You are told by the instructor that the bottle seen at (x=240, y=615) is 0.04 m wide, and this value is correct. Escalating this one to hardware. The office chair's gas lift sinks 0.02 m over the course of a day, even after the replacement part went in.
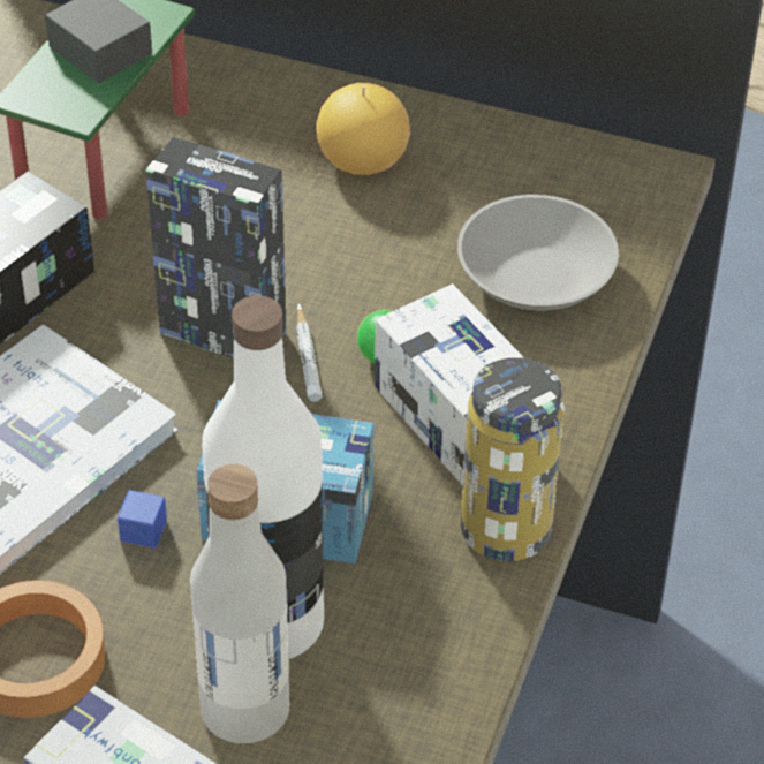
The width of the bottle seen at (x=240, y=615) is 0.04 m.
